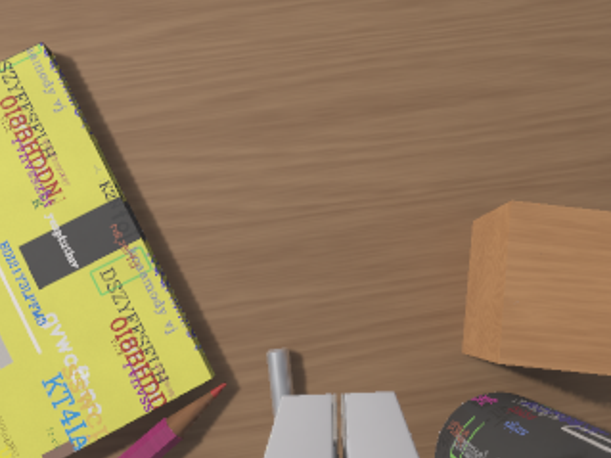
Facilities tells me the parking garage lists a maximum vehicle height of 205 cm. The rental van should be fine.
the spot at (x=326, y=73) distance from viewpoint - 29 cm
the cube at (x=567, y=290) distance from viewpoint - 22 cm
